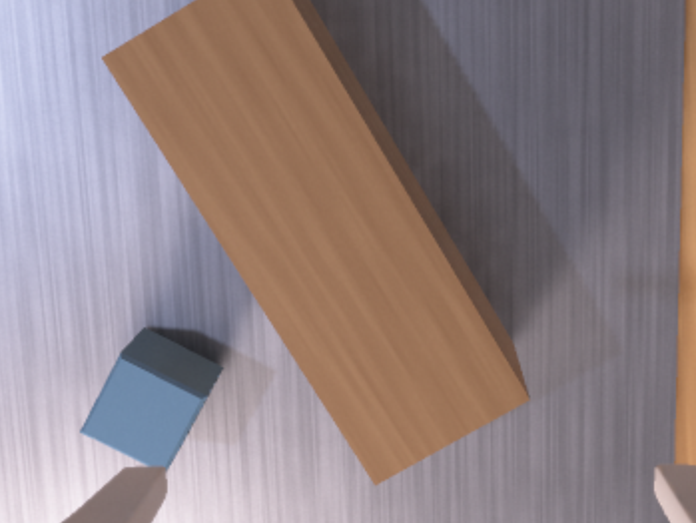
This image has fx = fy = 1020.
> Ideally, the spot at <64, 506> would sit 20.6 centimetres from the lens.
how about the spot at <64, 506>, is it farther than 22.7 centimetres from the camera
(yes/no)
Yes.
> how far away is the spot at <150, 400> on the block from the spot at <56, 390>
About 4.5 centimetres.
